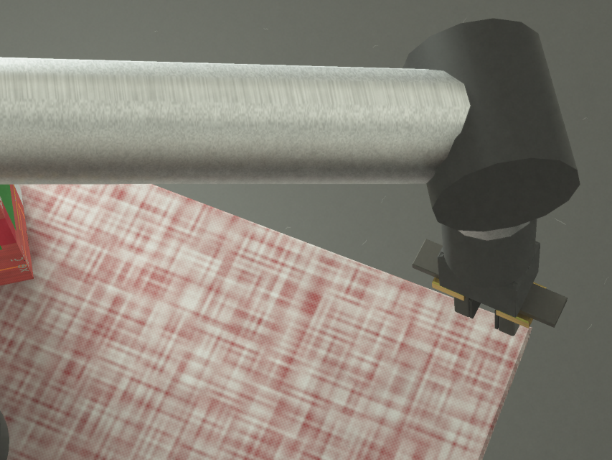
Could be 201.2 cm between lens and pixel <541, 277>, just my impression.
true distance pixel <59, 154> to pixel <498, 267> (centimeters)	27.4
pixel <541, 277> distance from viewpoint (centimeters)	176.6
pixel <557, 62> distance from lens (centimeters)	190.6
